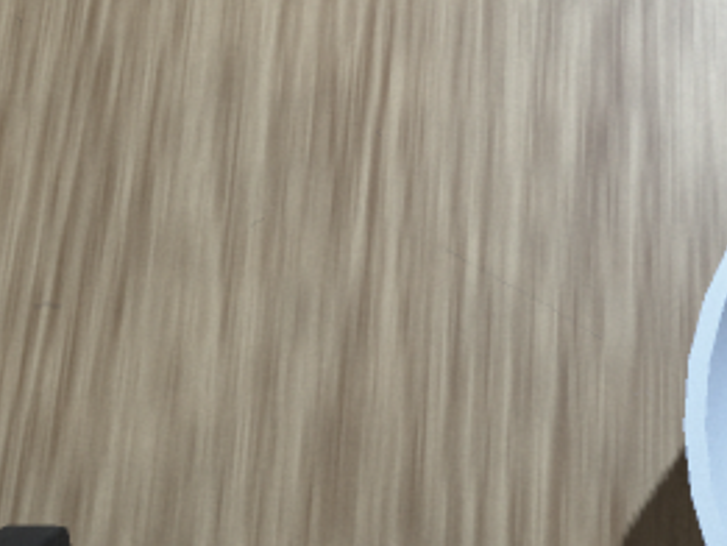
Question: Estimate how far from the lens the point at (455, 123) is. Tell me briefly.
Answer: The point at (455, 123) has a depth from the camera of 22.5 centimeters.

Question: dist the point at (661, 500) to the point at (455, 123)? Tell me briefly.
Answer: Measured point to point, the point at (661, 500) and the point at (455, 123) are 8.3 centimeters apart.

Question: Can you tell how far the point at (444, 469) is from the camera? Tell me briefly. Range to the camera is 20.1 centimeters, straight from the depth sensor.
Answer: The depth of the point at (444, 469) is 20.1 centimeters.

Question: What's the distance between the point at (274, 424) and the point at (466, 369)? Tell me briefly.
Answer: The point at (274, 424) and the point at (466, 369) are 3.6 centimeters apart.

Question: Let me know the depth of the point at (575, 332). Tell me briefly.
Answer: The camera is separated from the point at (575, 332) by 20.5 centimeters.

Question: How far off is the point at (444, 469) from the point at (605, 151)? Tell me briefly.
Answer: Between the point at (605, 151) and the point at (444, 469), the distance is 6.9 centimeters.

